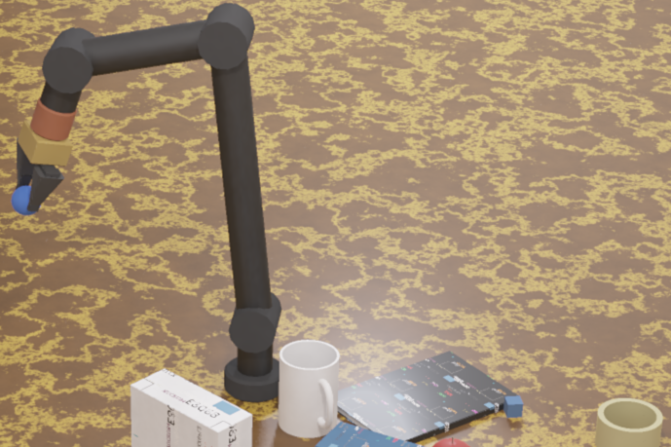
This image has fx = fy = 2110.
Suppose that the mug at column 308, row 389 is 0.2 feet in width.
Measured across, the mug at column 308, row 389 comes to 0.2 feet.
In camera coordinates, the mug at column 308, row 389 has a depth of 7.3 feet.
